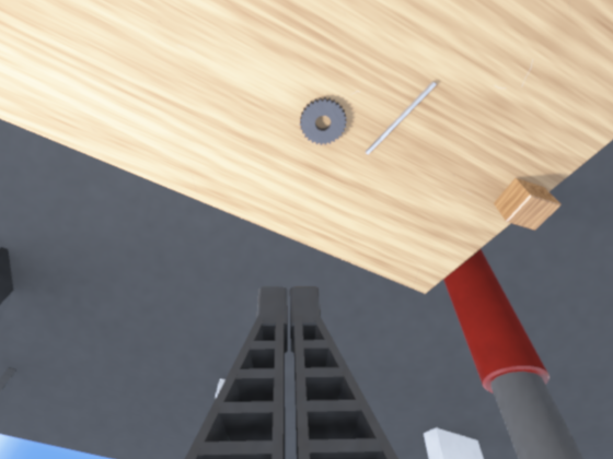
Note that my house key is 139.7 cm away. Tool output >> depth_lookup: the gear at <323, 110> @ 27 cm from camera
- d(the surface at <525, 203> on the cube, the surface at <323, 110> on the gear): 19.3 cm
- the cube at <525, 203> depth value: 29.3 cm
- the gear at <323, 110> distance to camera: 27 cm
